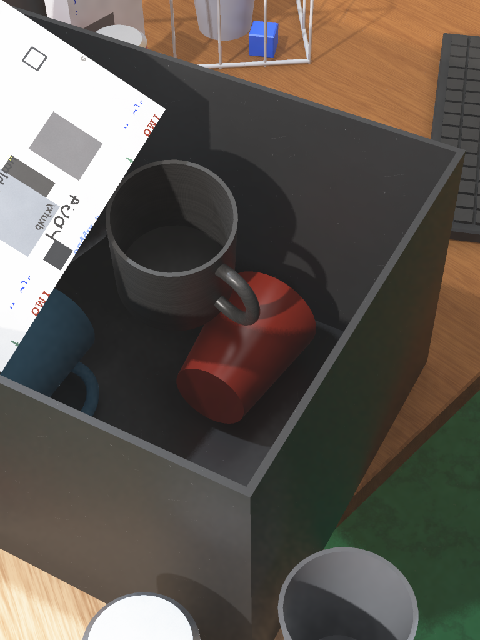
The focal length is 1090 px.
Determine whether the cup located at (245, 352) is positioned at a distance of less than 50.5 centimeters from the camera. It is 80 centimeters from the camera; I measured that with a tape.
No.
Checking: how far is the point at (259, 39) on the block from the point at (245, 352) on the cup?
47.2 centimeters.
